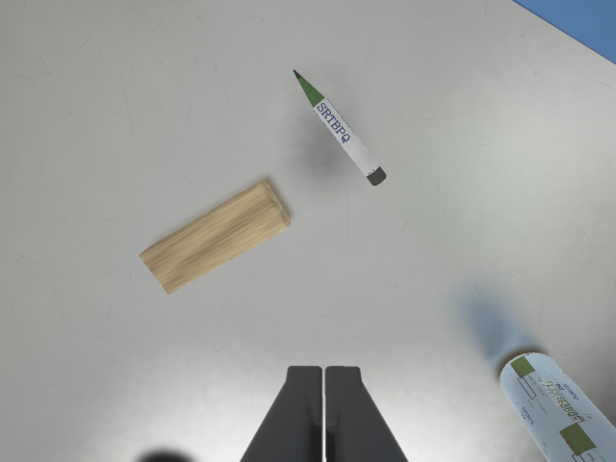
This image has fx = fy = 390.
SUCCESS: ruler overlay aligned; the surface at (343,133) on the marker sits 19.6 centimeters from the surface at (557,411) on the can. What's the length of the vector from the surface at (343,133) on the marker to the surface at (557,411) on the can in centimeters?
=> 19.6
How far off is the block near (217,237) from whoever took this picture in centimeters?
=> 23
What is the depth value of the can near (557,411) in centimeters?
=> 21.6
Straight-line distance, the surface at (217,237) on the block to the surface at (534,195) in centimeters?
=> 19.1
